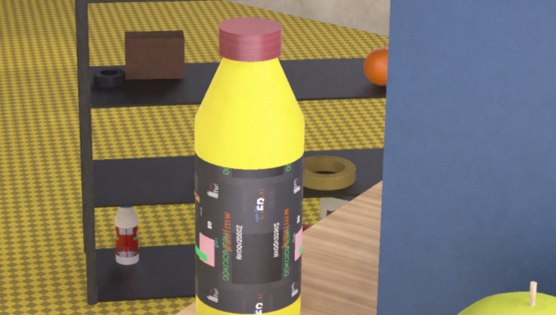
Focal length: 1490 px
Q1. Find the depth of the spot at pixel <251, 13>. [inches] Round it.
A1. About 179 in.

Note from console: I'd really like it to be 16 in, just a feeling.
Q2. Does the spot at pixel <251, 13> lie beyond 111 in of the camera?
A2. Yes.

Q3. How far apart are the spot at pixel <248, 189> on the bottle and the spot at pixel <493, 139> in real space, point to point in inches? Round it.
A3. About 5 in.

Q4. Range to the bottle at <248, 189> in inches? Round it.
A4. About 28 in.

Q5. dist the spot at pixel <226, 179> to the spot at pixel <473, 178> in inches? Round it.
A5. About 5 in.

